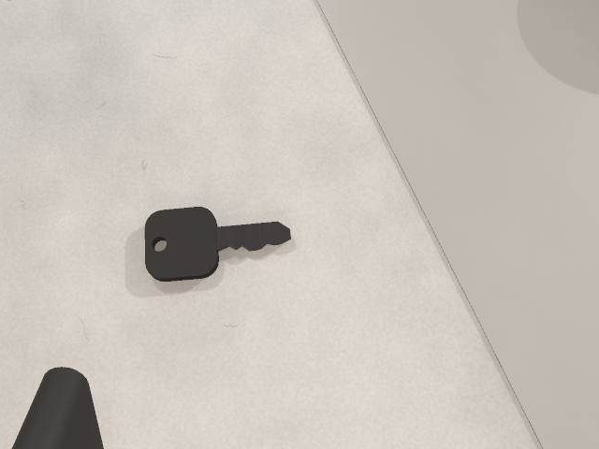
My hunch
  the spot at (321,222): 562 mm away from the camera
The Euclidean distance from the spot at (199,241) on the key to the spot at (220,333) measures 24 mm.
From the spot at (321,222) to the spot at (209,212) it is 30 mm.
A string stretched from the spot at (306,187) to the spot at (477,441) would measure 76 mm.
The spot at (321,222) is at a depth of 183 mm.
